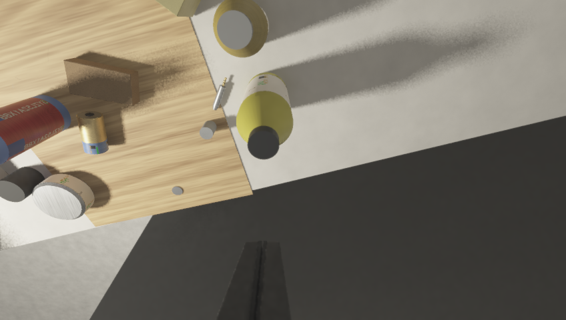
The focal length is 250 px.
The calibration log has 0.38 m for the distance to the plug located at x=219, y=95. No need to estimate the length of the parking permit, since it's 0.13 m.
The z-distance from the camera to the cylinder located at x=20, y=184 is 0.413 m.
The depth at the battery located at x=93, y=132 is 0.38 m.
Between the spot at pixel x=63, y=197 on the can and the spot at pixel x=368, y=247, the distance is 0.681 m.
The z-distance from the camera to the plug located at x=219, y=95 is 0.38 m.
